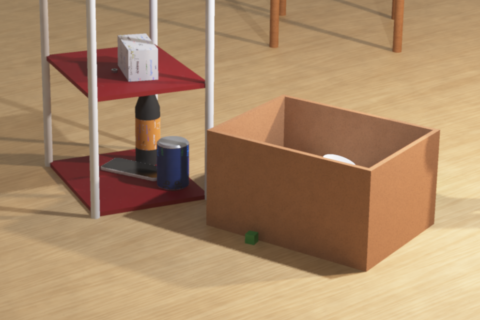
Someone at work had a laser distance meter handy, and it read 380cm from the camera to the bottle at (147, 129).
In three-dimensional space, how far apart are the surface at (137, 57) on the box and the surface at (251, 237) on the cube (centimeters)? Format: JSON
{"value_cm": 54}
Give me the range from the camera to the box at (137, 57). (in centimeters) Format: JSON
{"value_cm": 353}
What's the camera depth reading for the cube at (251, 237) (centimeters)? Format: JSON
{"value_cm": 338}
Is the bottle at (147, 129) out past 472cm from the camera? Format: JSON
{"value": false}
